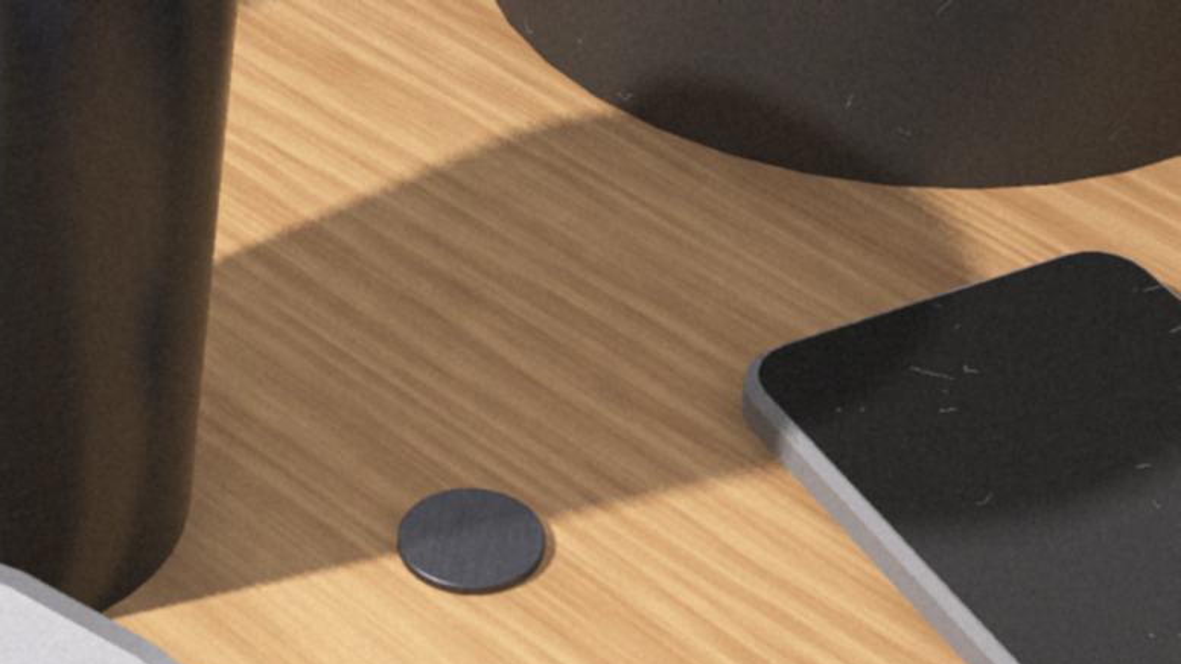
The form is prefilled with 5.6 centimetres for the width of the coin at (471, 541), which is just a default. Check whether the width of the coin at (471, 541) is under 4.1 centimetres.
yes
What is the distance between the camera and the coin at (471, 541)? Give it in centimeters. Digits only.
40.9
